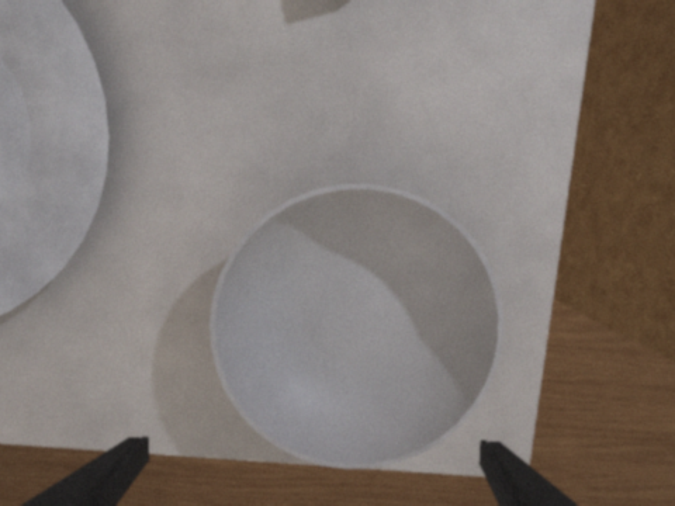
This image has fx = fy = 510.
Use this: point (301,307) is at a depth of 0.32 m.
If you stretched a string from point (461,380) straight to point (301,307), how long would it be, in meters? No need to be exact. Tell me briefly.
Straight-line distance, point (461,380) to point (301,307): 0.11 m.
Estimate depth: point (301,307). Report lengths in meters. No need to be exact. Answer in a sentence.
Relative to the camera, point (301,307) sits at a depth of 0.32 m.
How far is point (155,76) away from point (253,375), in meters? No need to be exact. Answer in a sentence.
Between point (155,76) and point (253,375), the distance is 0.19 m.
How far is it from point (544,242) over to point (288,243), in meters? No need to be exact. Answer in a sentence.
Point (544,242) and point (288,243) are 0.16 m apart.
